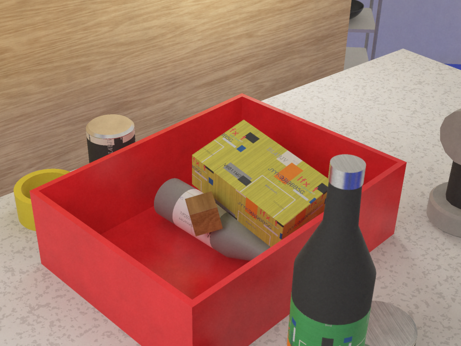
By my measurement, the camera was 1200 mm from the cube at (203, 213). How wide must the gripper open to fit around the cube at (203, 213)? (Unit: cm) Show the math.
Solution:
Distance from the camera = 120.0 cm (as stated)
Opposite edges: (190, 217), (217, 209)
Size in the image = sqrt((217 - 190)^2 + (217 - 209)^2) = 28 px
Focal length: about 700 px
Physical size = distance from the camera * size in the image / focal length = 120.0 * 28 / 700 = 4.8 cm
